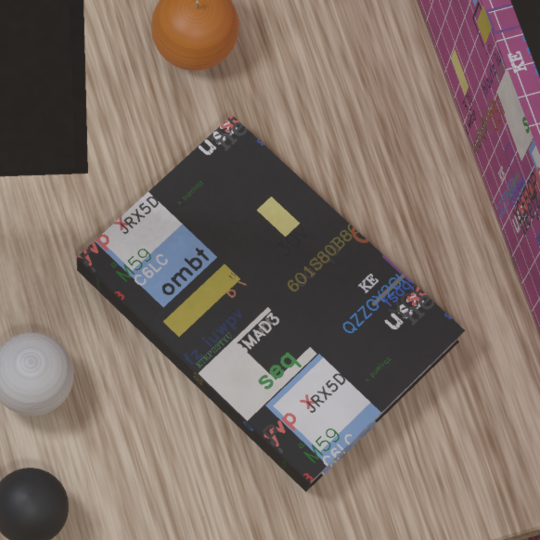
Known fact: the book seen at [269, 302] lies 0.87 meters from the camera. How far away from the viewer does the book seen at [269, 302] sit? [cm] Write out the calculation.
Depth = 87.0 cm (from the question)
So the depth is 87.0 cm.
